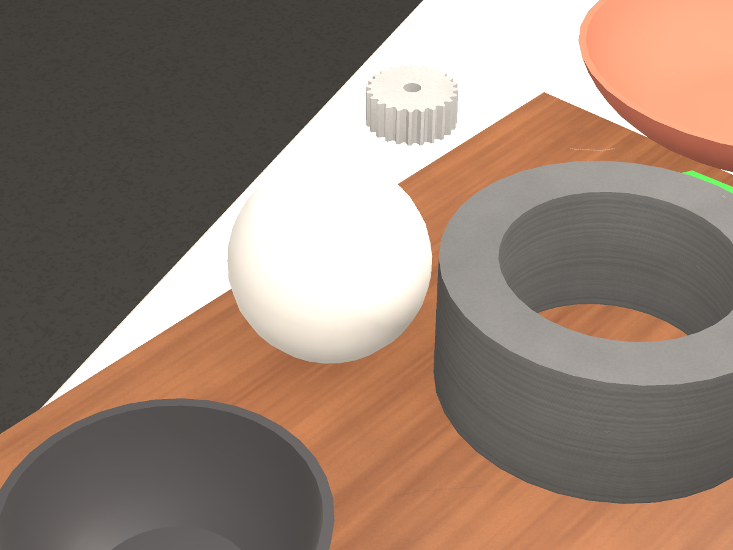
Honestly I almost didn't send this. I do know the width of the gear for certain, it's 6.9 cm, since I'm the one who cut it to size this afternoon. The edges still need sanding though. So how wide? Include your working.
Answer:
Physical size = 6.9 cm (from the question)
There's nothing to calculate: the width is 6.9 cm.
